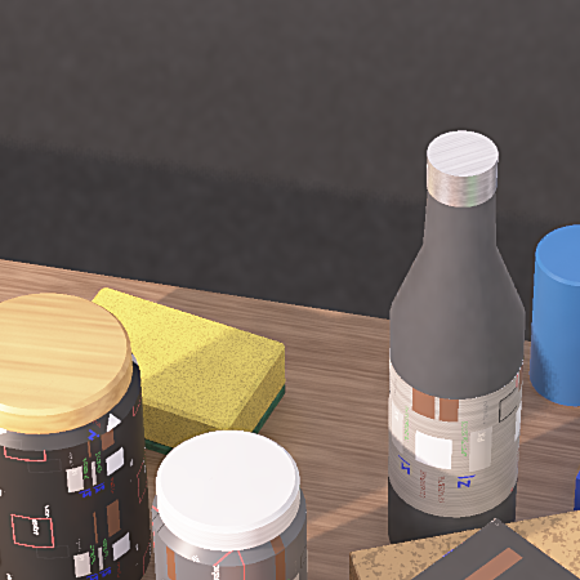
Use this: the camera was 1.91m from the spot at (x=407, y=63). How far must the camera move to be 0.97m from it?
0.94m

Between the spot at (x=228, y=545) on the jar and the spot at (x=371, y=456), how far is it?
0.18m

